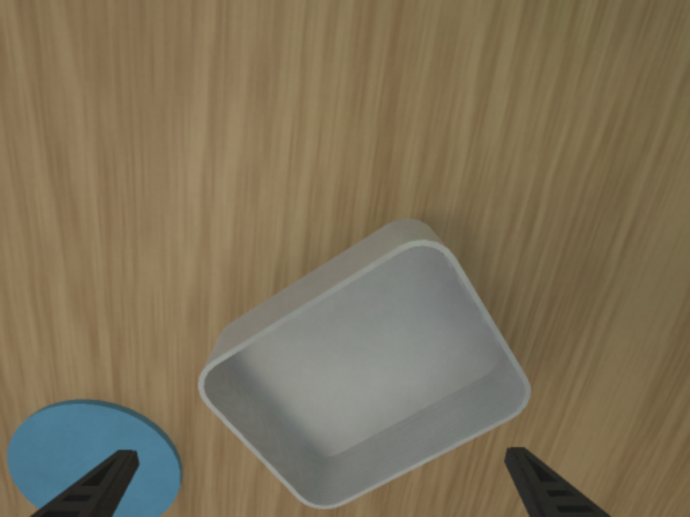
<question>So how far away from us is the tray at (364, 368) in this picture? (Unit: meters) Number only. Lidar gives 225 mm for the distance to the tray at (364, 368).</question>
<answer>0.225</answer>
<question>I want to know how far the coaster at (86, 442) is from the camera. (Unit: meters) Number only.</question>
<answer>0.235</answer>
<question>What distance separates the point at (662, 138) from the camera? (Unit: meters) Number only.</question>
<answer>0.19</answer>
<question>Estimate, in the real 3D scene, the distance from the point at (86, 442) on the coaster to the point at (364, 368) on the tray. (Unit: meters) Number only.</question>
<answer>0.166</answer>
